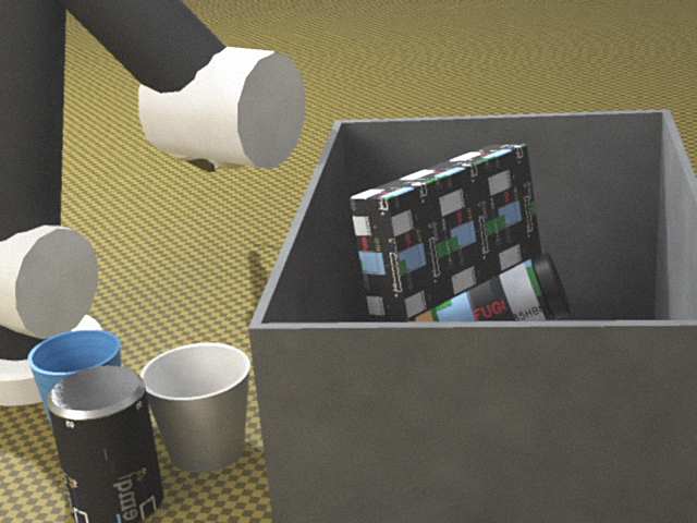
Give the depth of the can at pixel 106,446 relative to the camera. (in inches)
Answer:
34.2 inches
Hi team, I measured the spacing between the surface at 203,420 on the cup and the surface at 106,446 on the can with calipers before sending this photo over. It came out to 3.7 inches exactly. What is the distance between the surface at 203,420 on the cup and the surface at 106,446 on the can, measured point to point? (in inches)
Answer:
3.7 inches
